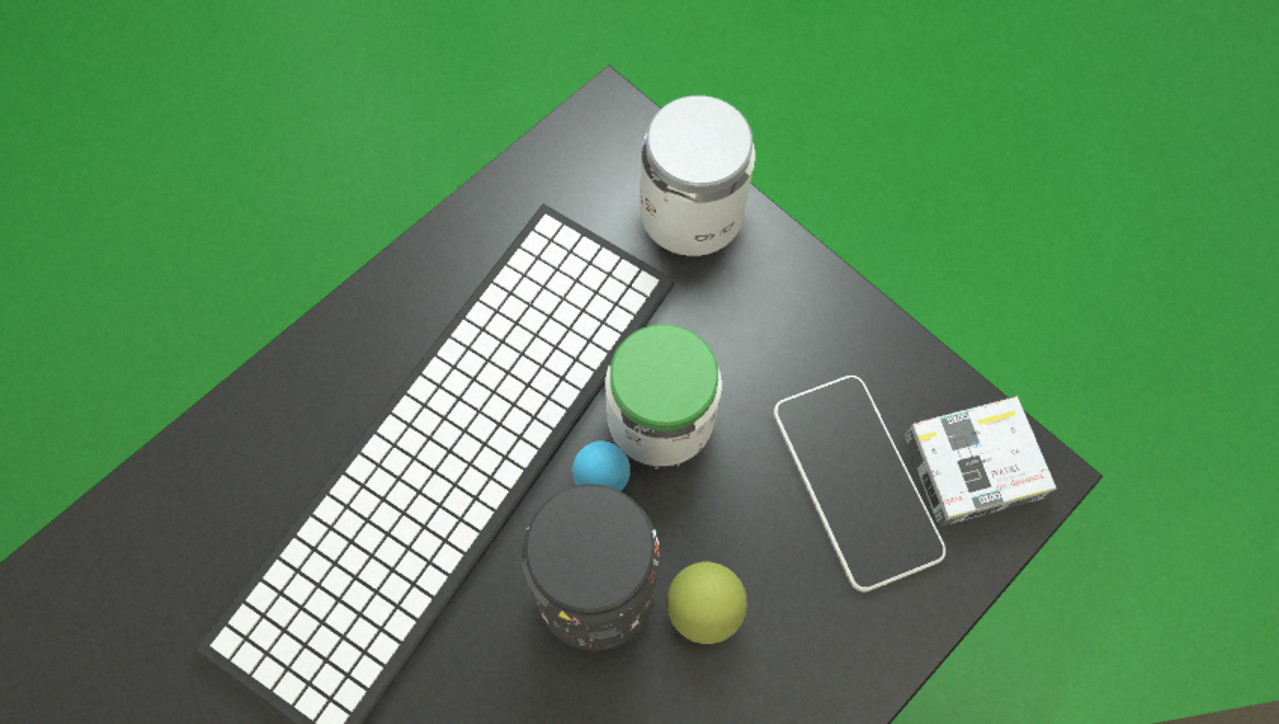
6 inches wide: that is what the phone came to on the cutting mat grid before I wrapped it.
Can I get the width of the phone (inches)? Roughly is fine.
6 inches
